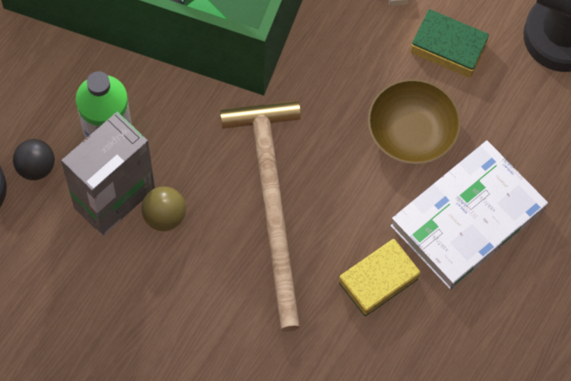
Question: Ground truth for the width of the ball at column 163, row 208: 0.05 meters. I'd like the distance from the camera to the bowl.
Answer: 2.01 meters

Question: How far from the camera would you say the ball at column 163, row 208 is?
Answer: 1.9 meters

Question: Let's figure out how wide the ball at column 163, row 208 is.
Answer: 0.05 meters

